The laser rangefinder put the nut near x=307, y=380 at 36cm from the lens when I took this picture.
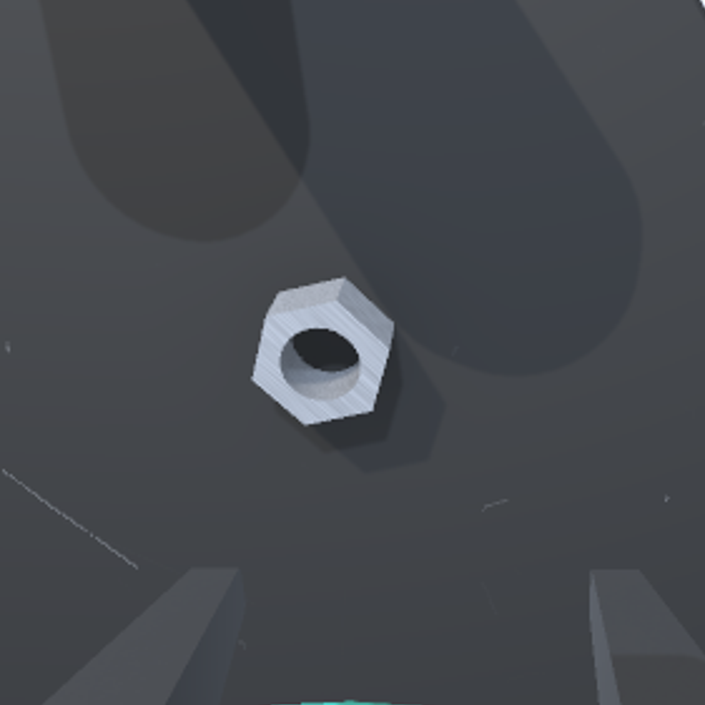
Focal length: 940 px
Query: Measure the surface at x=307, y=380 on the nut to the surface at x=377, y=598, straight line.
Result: 11.6cm
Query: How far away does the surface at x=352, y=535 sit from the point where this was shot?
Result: 40.2cm
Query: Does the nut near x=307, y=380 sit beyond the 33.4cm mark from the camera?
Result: Yes
